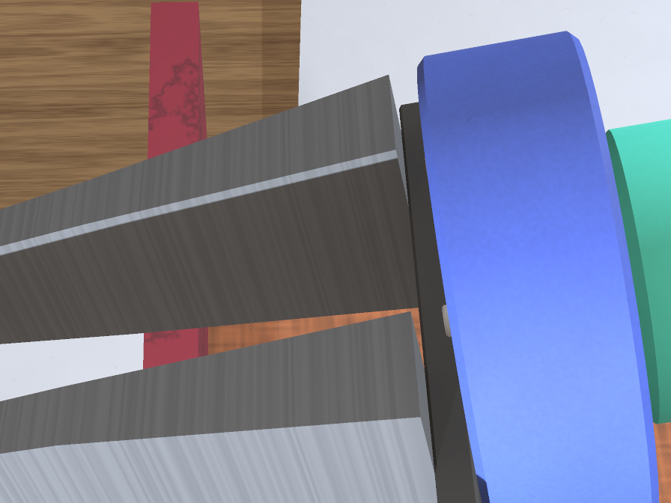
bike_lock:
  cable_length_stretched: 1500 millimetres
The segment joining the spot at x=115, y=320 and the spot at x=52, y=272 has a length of 17 millimetres.
